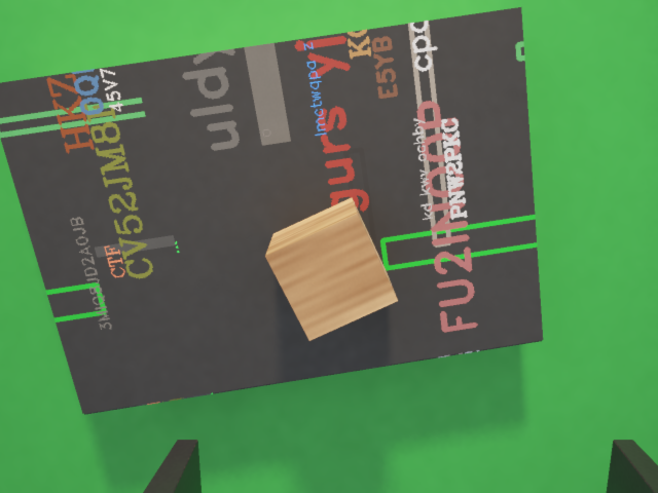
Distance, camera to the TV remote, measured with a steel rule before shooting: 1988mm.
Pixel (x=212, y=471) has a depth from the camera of 259mm.
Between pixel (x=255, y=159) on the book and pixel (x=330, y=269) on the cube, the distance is 51mm.
